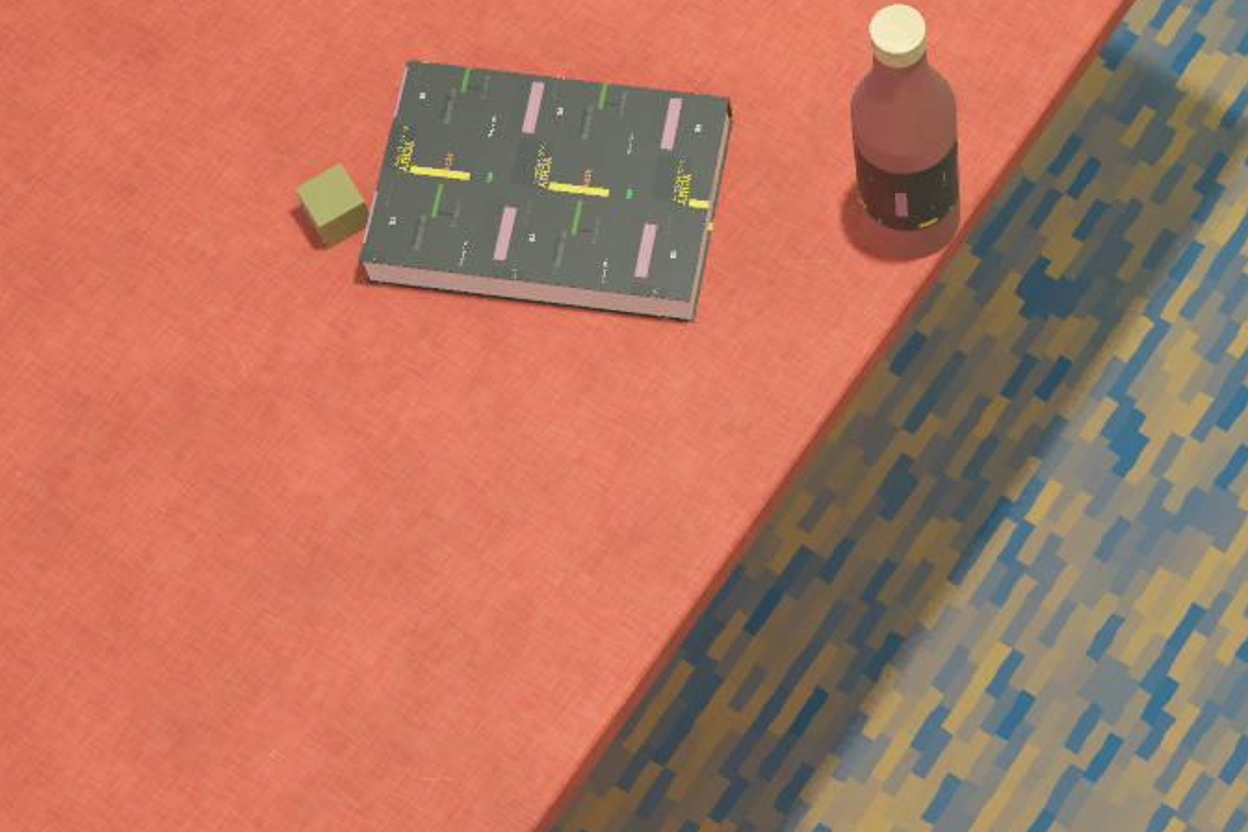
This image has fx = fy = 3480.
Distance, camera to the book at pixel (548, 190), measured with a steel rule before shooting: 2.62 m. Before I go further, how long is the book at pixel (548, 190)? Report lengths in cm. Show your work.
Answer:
Distance = 262.0 cm (as stated)
Endpoints: (381, 169), (713, 210)
Span in pixels = √((713 − 381)² + (210 − 169)²) = 335 px
True span = distance × span in pixels / focal length = 262.0 × 335 / 3480 = 25.2 cm
